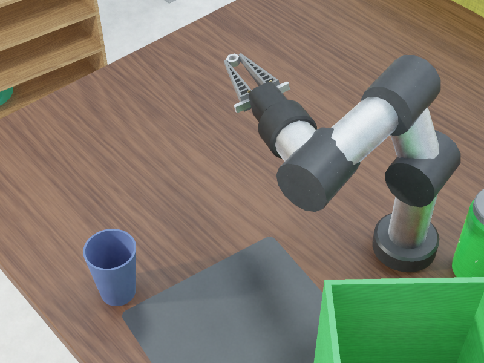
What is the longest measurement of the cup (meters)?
0.116
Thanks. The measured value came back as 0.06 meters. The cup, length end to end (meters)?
0.06
